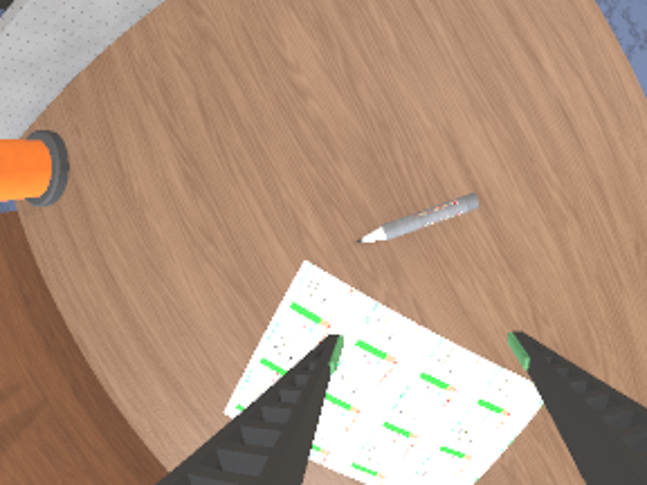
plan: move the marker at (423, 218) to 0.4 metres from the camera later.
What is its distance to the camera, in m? Approx. 0.324 metres.
